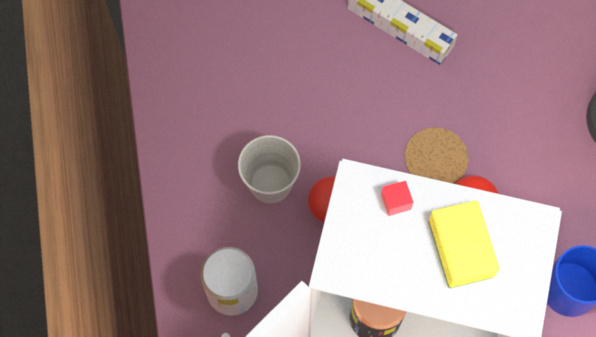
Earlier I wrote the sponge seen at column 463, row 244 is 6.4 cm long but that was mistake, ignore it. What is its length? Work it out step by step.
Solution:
Depth: about 118.9 cm
Endpoints: (452, 205), (475, 282)
Size in pixels = sqrt((475 - 452)^2 + (282 - 205)^2) = 80 px
Focal length: about 1040 px
Actual size = depth * size in pixels / focal length = 118.9 * 80 / 1040 = 9.1 cm
